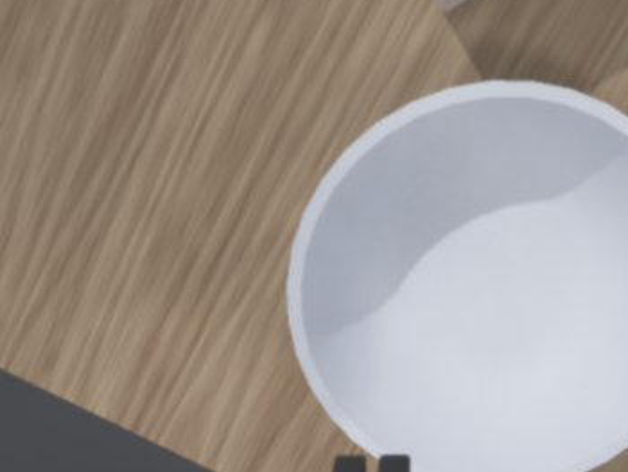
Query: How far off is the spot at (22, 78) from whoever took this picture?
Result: ~17.4 cm
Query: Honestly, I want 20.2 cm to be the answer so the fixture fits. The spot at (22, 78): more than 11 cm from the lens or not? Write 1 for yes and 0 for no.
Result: 1
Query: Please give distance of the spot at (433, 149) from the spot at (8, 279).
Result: ~11.5 cm
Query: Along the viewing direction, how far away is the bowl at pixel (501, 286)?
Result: ~16.2 cm
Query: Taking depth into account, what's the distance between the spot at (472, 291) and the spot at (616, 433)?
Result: ~4.9 cm
